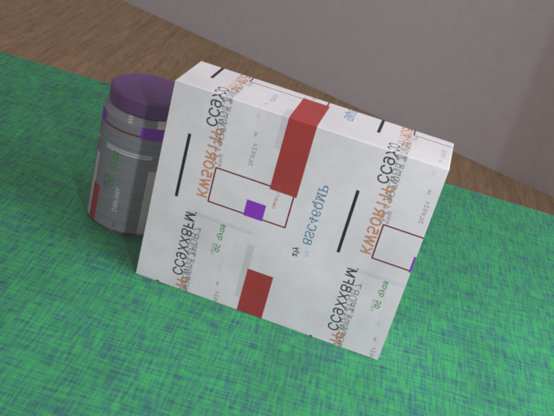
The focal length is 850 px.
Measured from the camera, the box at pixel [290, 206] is 62 cm away.
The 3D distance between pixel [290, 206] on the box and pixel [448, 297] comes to 22.1 cm.
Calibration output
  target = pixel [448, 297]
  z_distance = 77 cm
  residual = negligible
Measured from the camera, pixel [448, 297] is 77 cm away.
